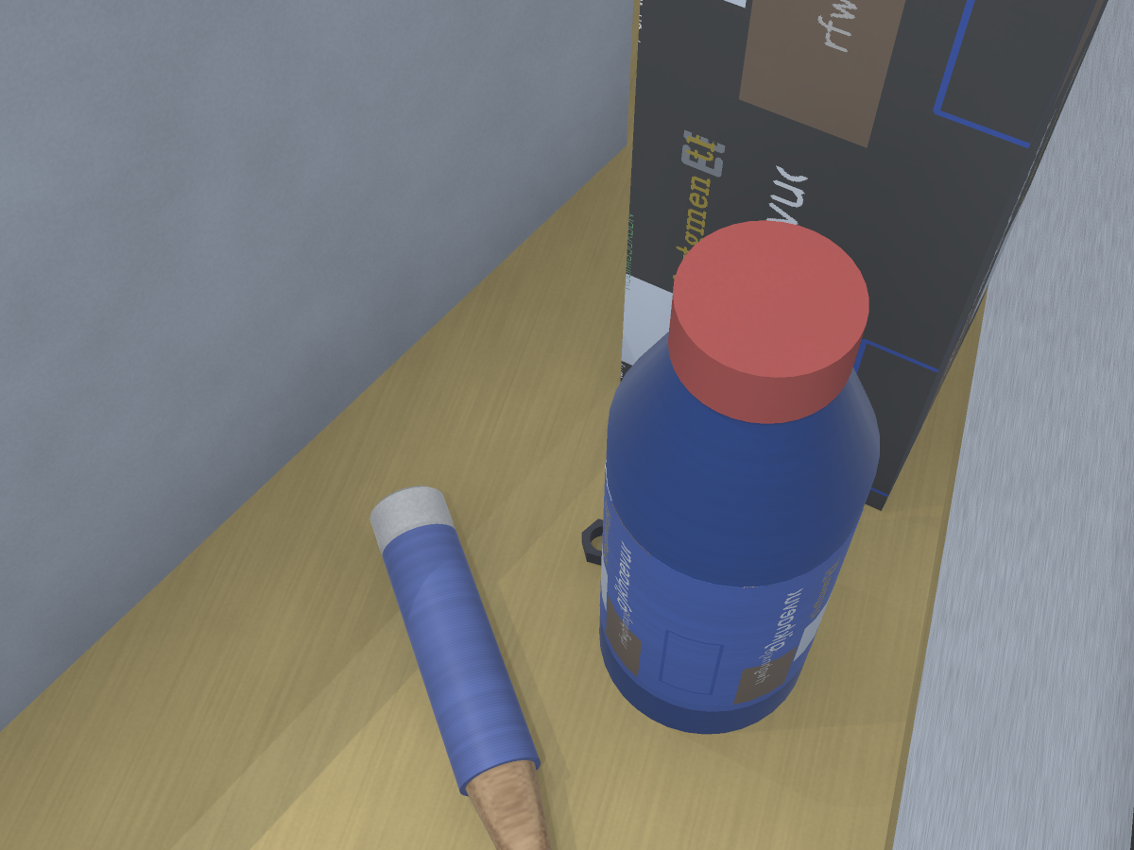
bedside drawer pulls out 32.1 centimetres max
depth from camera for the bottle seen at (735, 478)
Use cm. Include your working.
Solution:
True size ≈ 4.6 cm
Edge pixels: (608, 430), (858, 521)
Apparent size = √((858 - 608)² + (521 - 430)²) = 266 px
Focal length ≈ 1380 px
Depth = focal length × true size / apparent size = 1380 × 4.6 / 266 = 23.9 cm
